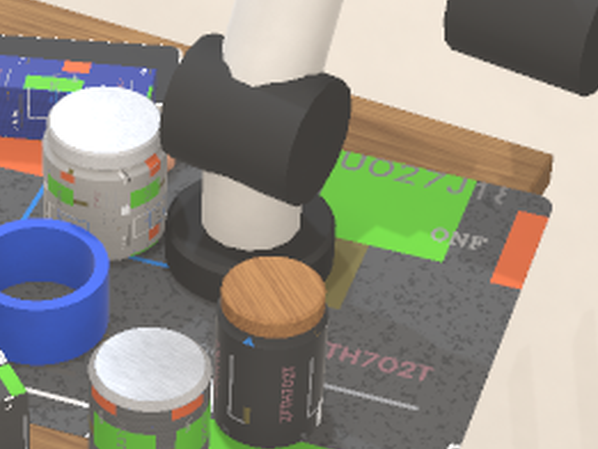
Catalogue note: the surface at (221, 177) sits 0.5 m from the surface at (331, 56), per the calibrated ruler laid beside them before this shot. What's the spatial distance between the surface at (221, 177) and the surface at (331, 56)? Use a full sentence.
Between the surface at (221, 177) and the surface at (331, 56), the distance is 0.5 m.
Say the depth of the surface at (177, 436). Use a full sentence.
The camera sees the surface at (177, 436) at a depth of 1.29 m.
